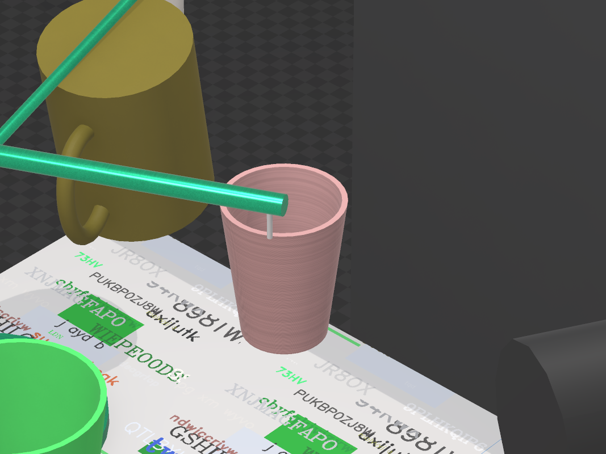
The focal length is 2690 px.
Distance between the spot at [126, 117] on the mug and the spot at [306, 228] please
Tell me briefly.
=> 0.12 metres or so.
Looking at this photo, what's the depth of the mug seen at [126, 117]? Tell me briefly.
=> 1.44 metres or so.
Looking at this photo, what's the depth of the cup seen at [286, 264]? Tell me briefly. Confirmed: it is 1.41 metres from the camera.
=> Based on your figure, 1.41 metres.
